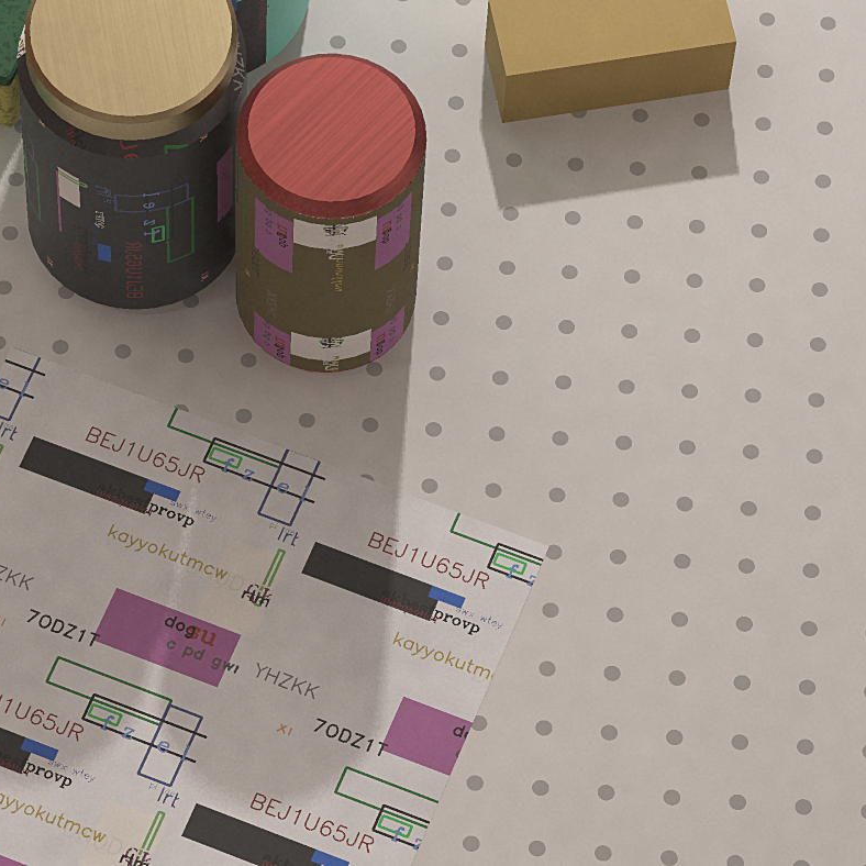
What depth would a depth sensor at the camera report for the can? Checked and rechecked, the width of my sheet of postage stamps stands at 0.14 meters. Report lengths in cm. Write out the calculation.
Actual size ≈ 6.5 cm
Endpoints: (236, 212), (421, 214)
Size in the image = sqrt((421 - 236)^2 + (214 - 212)^2) = 185 px
Focal length ≈ 5230 px
Depth = focal length * actual size / size in the image = 5230 * 6.5 / 185 = 183.8 cm
